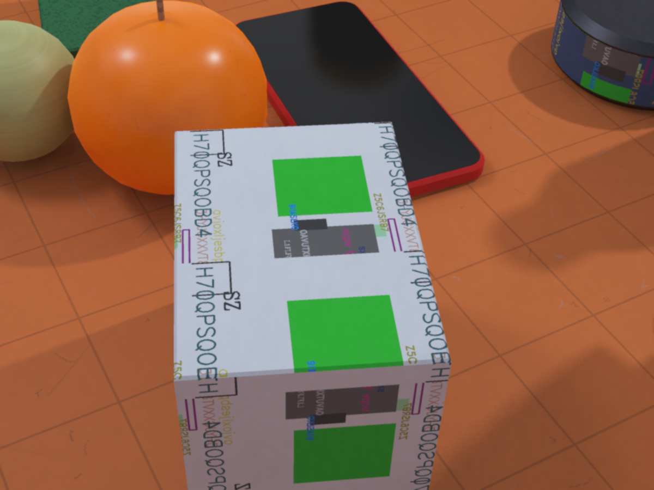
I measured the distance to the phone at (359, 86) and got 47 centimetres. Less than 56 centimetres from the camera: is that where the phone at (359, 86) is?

Yep

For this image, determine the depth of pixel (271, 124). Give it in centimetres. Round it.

46

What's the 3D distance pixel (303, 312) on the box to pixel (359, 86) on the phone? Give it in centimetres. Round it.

22

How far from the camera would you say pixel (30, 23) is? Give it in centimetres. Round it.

52

